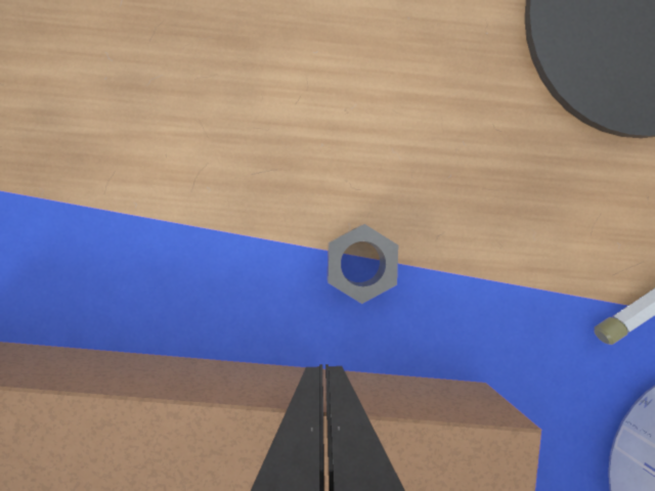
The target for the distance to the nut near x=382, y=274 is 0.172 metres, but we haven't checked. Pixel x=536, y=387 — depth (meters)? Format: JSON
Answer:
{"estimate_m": 0.157}
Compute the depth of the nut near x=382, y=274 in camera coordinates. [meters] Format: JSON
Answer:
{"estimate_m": 0.142}
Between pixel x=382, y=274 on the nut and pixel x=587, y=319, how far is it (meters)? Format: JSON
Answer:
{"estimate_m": 0.091}
